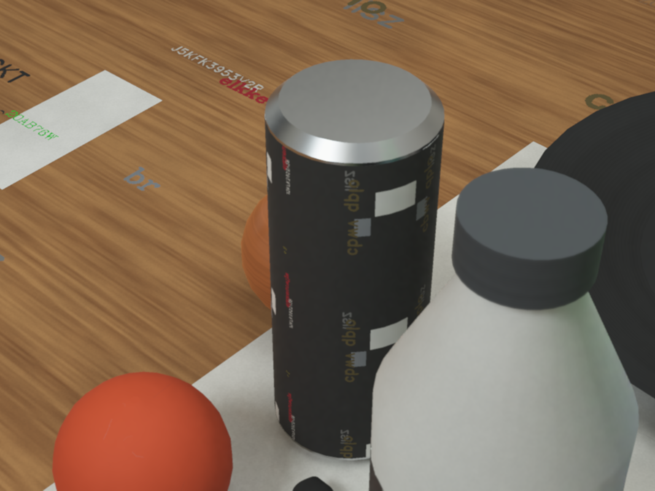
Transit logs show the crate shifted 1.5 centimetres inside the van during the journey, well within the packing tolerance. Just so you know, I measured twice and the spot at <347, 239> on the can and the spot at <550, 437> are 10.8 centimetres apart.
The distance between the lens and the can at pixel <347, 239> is 32.2 centimetres.
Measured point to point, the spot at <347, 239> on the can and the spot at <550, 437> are 10.8 centimetres apart.
